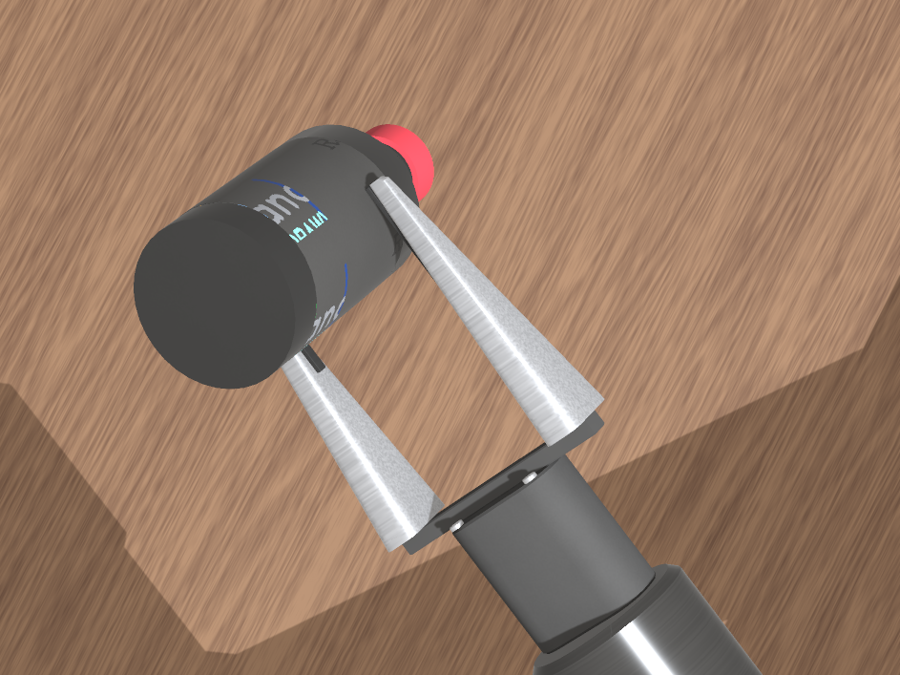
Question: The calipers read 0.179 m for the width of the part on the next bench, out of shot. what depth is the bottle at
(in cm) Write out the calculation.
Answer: Physical size ≈ 5.5 cm
Edges: (234, 178), (344, 313)
Size in pixels = sqrt((344 - 234)^2 + (313 - 178)^2) = 174 px
Focal length ≈ 3220 px
Distance = focal length * physical size / size in pixels = 3220 * 5.5 / 174 = 101.8 cm
